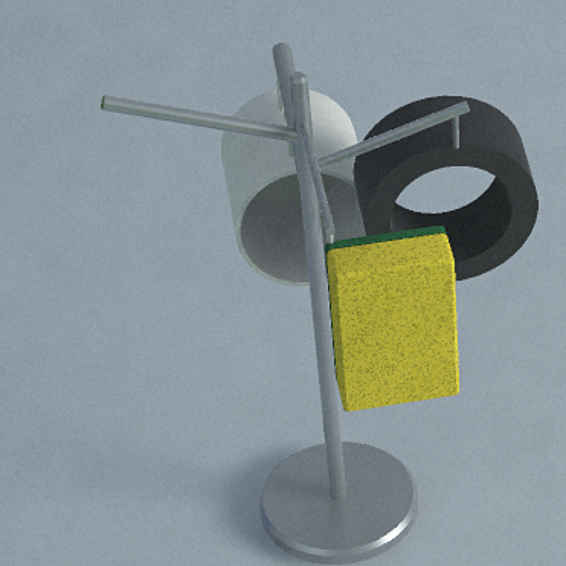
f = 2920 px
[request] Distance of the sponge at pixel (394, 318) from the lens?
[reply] Approximately 5.4 feet
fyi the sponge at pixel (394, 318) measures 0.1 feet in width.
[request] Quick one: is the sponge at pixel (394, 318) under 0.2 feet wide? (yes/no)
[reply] Yes
